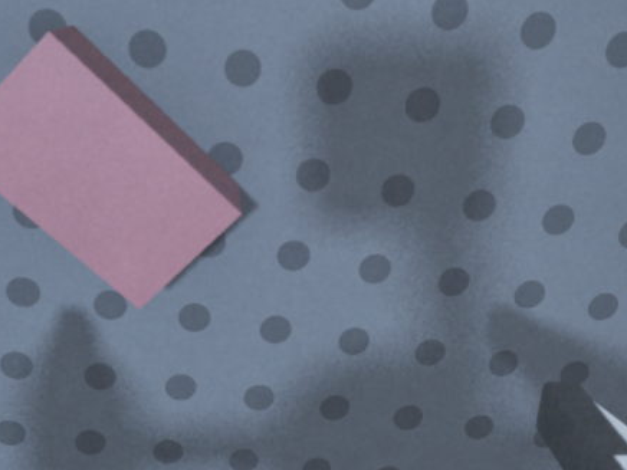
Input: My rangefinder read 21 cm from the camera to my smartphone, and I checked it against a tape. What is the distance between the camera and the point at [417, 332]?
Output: Close to 18.3 cm.
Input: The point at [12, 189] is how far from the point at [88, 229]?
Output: That's roughly 1.8 cm.
